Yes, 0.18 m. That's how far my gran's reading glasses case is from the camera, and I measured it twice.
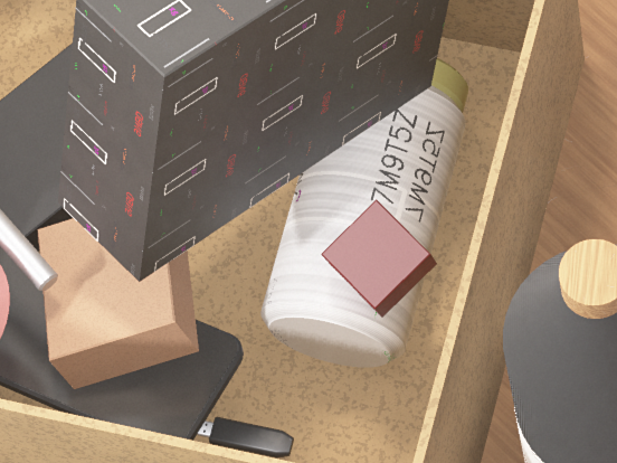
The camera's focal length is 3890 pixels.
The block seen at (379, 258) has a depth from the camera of 1.86 m.
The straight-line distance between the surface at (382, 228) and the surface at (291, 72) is 0.1 m.
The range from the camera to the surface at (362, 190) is 1.91 m.
